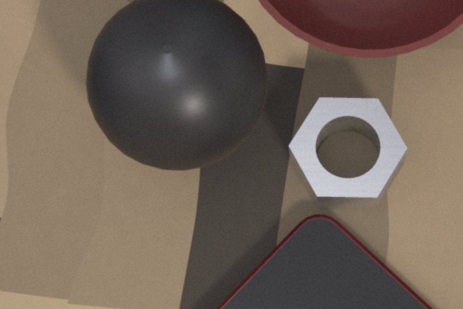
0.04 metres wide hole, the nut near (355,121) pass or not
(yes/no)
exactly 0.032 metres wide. yes
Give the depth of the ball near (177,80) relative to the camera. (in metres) 0.347 metres
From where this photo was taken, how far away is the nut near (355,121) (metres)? 0.382 metres
